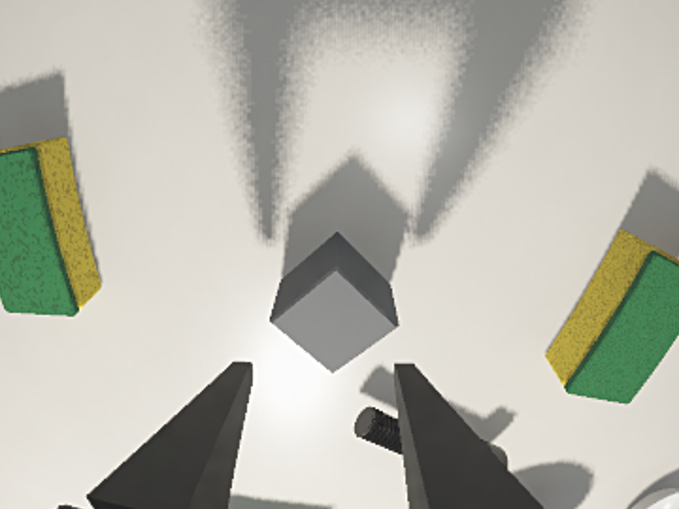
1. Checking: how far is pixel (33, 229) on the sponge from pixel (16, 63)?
3.6 inches or so.
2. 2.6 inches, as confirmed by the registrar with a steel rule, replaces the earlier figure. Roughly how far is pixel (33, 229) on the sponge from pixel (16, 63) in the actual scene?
No need to estimate: it's 2.6 inches.
